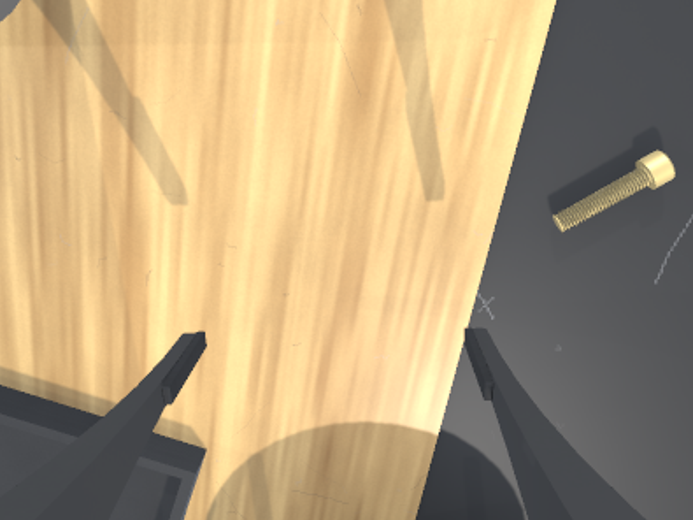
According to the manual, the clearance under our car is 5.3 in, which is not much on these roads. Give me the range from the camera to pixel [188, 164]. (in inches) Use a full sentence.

Seen from the camera, pixel [188, 164] lies at a depth of 6.2 in.

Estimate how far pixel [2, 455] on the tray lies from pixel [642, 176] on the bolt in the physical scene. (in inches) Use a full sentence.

Measured point to point, pixel [642, 176] on the bolt and pixel [2, 455] on the tray are 9 in apart.

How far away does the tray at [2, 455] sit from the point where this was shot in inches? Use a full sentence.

The camera is separated from the tray at [2, 455] by 7.5 in.

